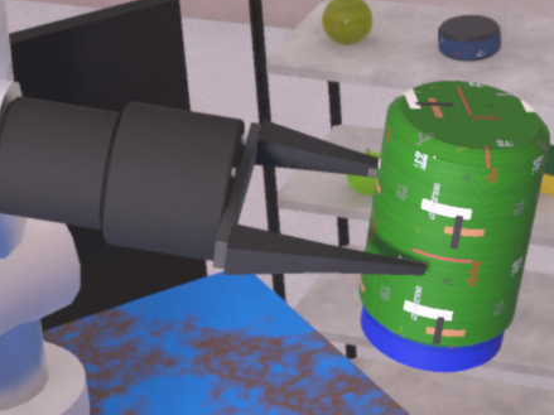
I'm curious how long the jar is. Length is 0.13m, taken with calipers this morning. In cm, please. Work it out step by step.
Real size = 13.0 cm (from the question)
Answer: 13.0 cm
